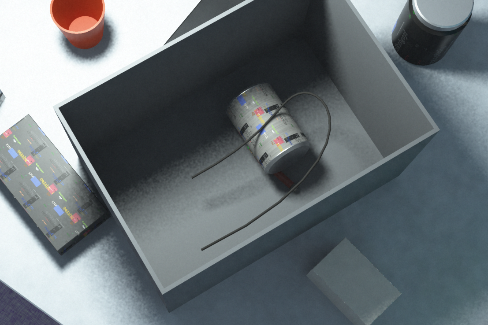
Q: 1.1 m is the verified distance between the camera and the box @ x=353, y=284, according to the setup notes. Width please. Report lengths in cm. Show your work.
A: Depth = 110.0 cm, as given
Endpoints: (325, 256), (381, 312)
Span in pixels = sqrt((381 - 325)^2 + (312 - 256)^2) = 79 px
Focal length ≈ 870 px
Physical span = depth * span in pixels / focal length = 110.0 * 79 / 870 = 10.0 cm
